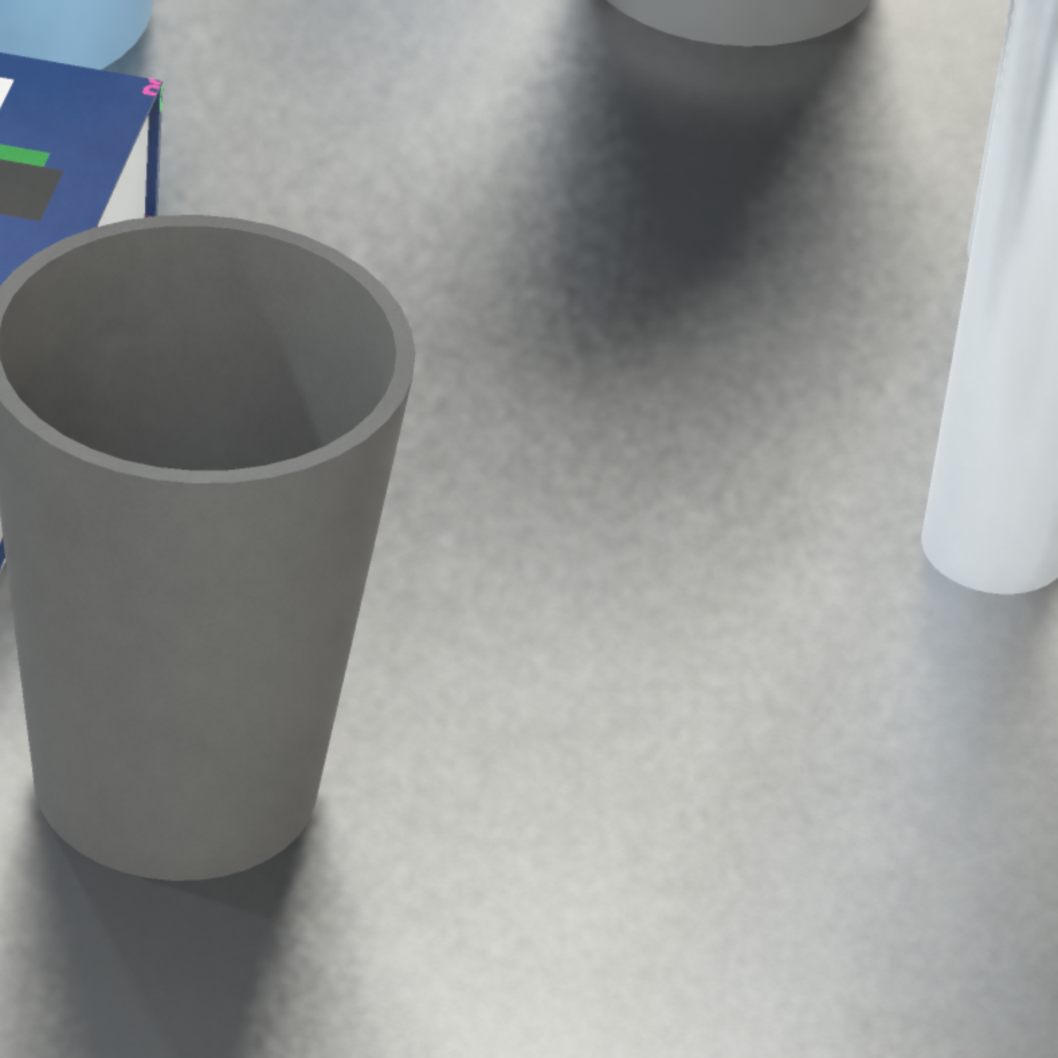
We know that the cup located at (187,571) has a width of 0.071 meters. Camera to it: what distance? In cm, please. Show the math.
Actual span = 7.1 cm (from the question)
Edge pixels: (6, 569), (378, 522)
Span in the image = sqrt((378 - 6)^2 + (569 - 522)^2) = 375 px
Focal length ≈ 4970 px
Depth = focal length * actual span / span in the image = 4970 * 7.1 / 375 = 94.1 cm
